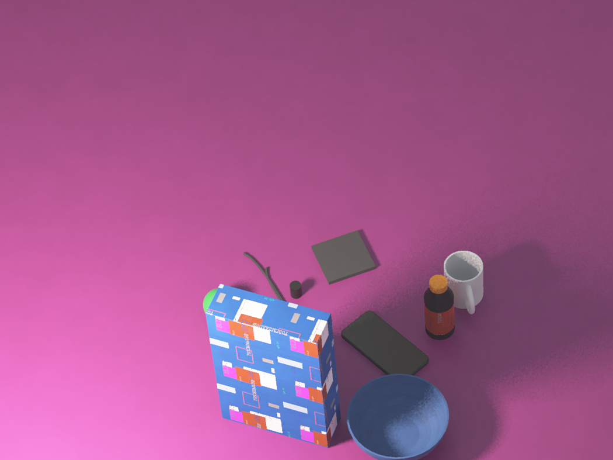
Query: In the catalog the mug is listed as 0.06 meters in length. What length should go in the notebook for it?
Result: No need to estimate: it's 0.06 meters.
